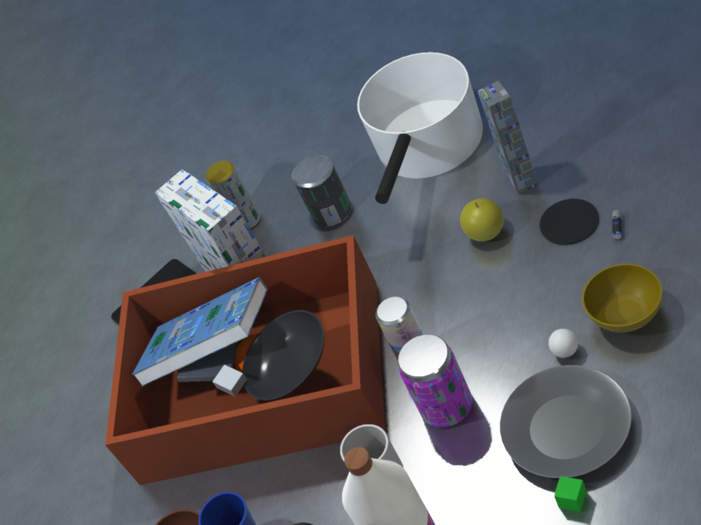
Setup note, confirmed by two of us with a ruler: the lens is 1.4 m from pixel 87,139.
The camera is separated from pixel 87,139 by 1.4 m.
